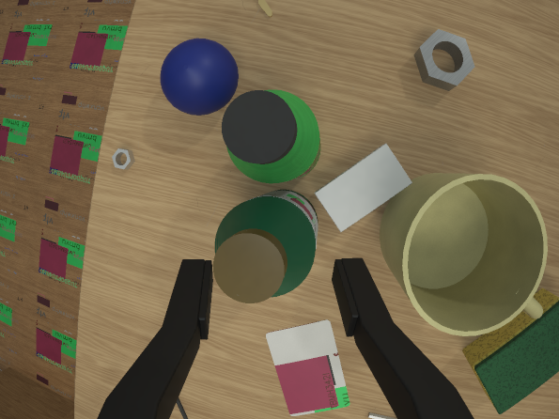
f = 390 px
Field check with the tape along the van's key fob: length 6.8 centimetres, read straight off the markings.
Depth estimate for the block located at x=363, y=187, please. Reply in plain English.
Roughly 26.6 centimetres.
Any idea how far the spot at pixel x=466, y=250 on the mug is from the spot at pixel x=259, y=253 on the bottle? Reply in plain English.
Roughly 19.6 centimetres in a straight line.
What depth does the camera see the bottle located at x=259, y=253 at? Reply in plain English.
Maybe 15.6 centimetres.
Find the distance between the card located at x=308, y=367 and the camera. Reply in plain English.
It's about 30.4 centimetres away.
